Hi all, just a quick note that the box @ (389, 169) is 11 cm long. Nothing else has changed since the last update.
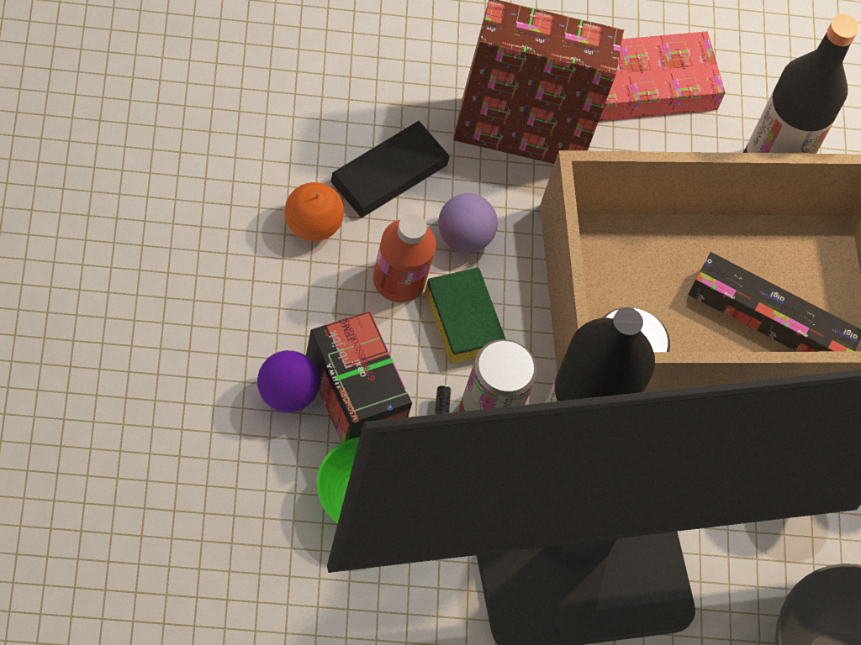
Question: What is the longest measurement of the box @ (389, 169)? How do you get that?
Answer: Actual size ≈ 11.0 cm (as stated)
No estimate is needed, so the answer is 11.0 cm.
